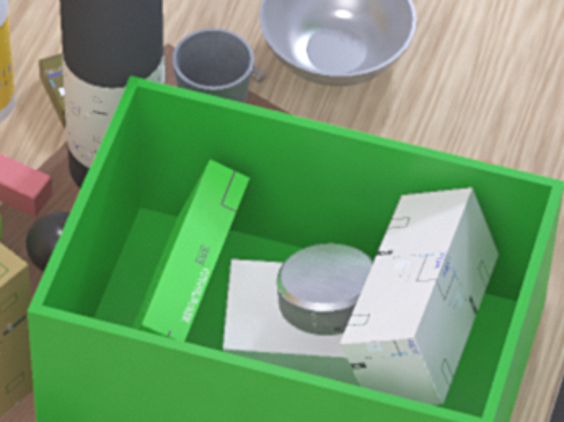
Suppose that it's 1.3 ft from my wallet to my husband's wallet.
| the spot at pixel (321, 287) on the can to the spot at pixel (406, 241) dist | 0.3 ft |
